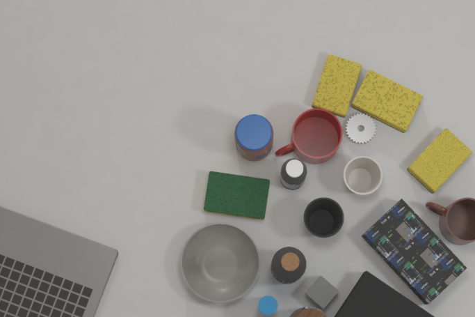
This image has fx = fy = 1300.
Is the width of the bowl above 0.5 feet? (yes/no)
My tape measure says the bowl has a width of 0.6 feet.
Yes.
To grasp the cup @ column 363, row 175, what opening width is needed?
0.3 feet.
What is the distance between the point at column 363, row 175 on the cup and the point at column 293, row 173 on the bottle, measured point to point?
0.8 feet.
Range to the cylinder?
9.5 feet.
